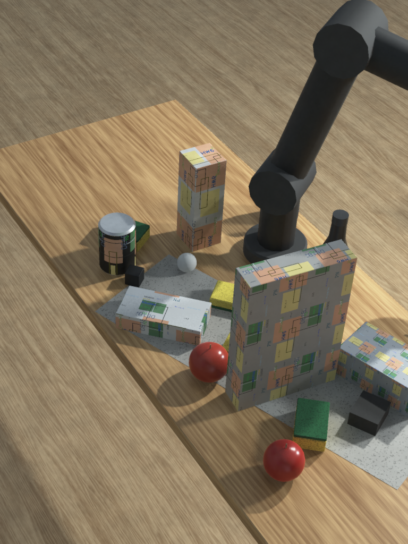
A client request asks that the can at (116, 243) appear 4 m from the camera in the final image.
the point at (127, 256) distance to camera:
2.01 m.
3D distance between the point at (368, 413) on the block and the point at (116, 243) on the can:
0.6 m.
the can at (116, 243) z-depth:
1.98 m.
